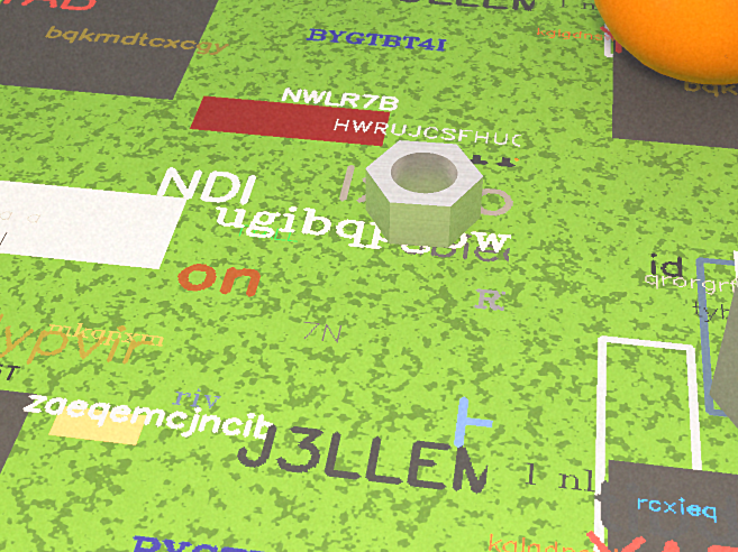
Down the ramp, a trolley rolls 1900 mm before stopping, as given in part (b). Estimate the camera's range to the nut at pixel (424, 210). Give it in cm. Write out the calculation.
True size ≈ 2.9 cm
Endpoints: (365, 190), (481, 198)
Size in the image = sqrt((481 - 365)^2 + (198 - 190)^2) = 116 px
Focal length ≈ 1330 px
Distance from the camera = focal length * true size / size in the image = 1330 * 2.9 / 116 = 33.2 cm
